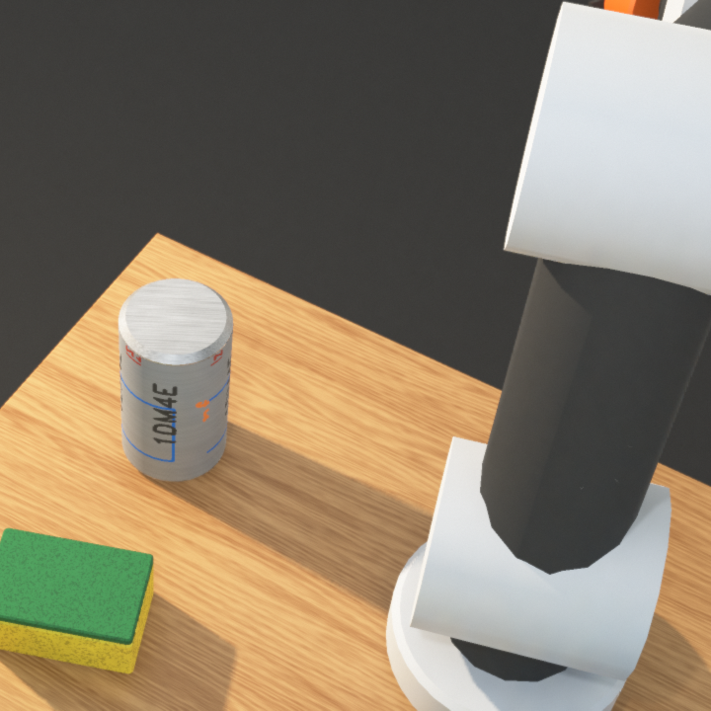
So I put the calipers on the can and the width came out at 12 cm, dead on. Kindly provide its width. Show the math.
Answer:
Actual size ≈ 12.0 cm (as stated)
There's nothing to calculate: the width is 12.0 cm.
